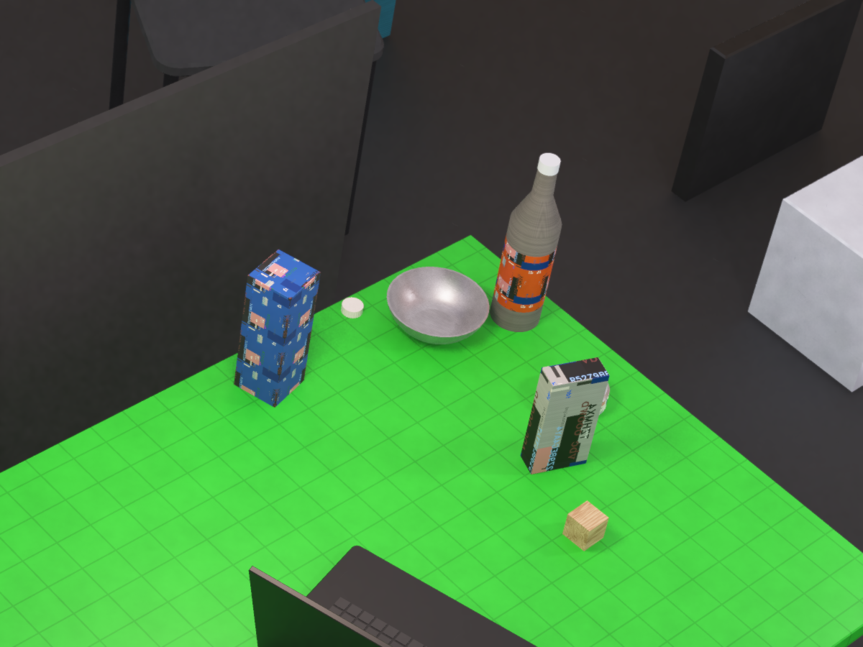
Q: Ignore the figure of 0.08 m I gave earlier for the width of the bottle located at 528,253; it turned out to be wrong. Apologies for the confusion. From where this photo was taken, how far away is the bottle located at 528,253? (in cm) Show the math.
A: Real size ≈ 7.5 cm
Edge pixels: (505, 236), (556, 247)
Apparent size = sqrt((556 - 505)^2 + (247 - 236)^2) = 52 px
Focal length ≈ 2510 px
Depth = focal length * real size / apparent size = 2510 * 7.5 / 52 = 362.0 cm
